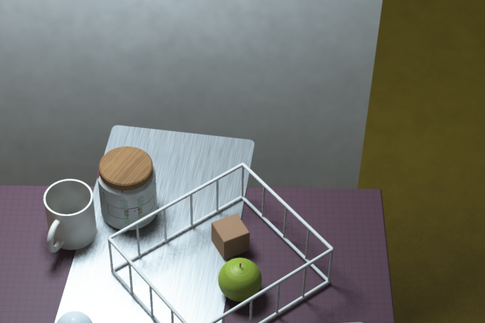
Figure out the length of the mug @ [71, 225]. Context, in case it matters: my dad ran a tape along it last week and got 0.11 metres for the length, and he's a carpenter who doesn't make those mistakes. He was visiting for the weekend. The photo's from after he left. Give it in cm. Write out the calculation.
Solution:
True span = 11.0 cm (given)
No estimate is needed, so the answer is 11.0 cm.
